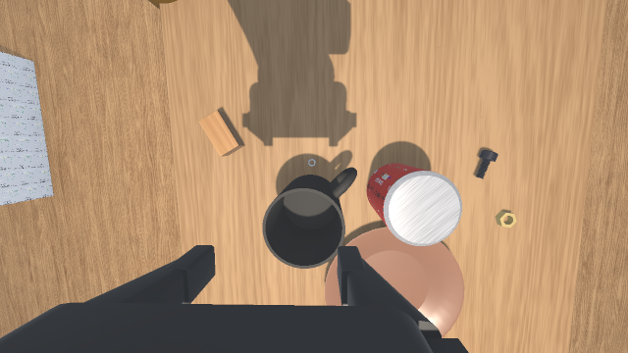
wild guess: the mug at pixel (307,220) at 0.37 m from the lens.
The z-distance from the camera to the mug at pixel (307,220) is 0.355 m.
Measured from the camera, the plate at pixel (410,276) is 0.358 m away.
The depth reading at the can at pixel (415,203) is 0.239 m.
